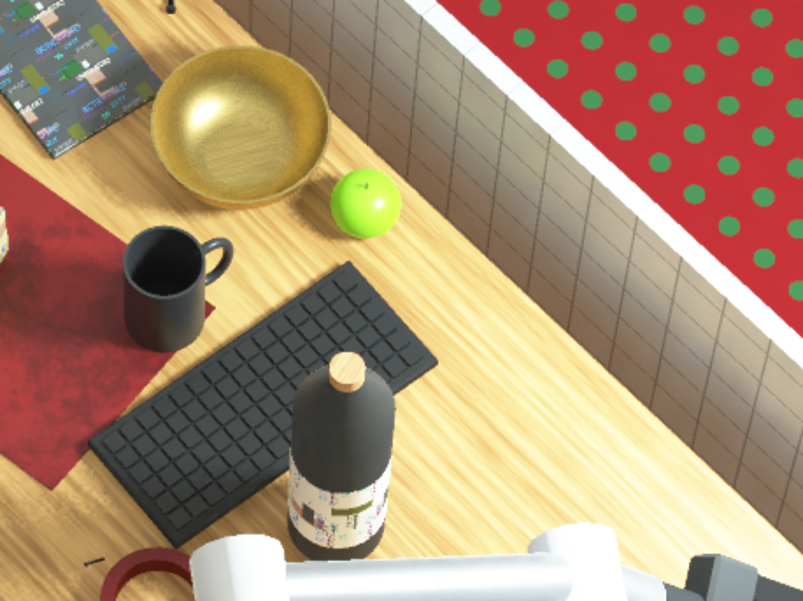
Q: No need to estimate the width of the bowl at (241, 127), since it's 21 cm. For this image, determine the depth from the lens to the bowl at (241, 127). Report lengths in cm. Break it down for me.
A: Physical size = 21.0 cm (your figure)
Opposite edges: (151, 127), (330, 127)
Size in the image = 330 - 151 = 179 px
Focal length ~ 4770 px
Distance from the camera = focal length * physical size / size in the image = 4770 * 21.0 / 179 = 559.6 cm
